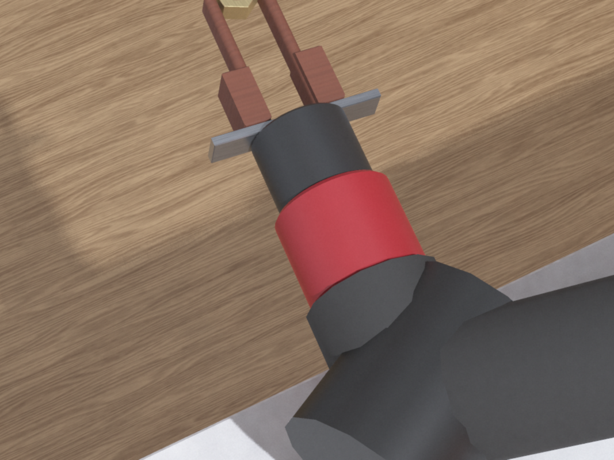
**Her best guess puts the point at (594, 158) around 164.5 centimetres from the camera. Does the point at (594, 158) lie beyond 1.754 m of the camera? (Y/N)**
Y

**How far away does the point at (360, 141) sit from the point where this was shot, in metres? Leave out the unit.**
2.128

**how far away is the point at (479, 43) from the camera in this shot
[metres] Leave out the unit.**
2.2

